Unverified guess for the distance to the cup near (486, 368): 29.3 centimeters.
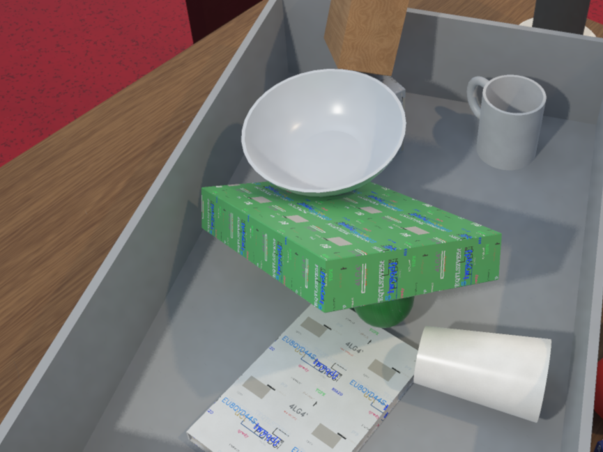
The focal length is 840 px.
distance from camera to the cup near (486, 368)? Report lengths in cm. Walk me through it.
Physical span ~ 5.8 cm
Opposite edges: (475, 402), (488, 333)
Span in the image = sqrt((488 - 475)**2 + (402 - 333)**2) = 70 px
Depth = focal length * physical span / span in the image = 840 * 5.8 / 70 = 69.6 cm
